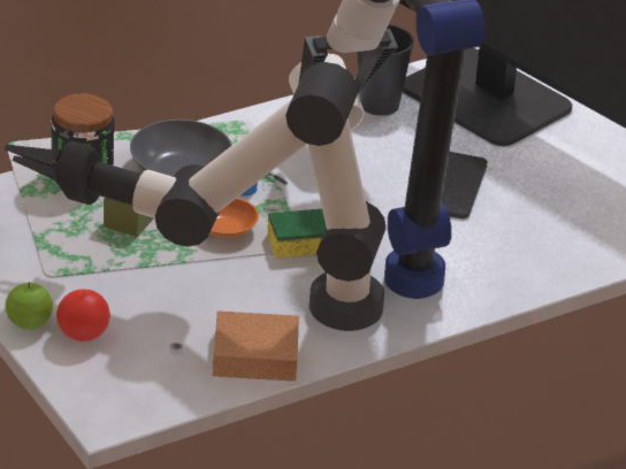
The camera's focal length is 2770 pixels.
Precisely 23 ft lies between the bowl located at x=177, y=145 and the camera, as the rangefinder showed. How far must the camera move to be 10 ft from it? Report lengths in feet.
13 ft
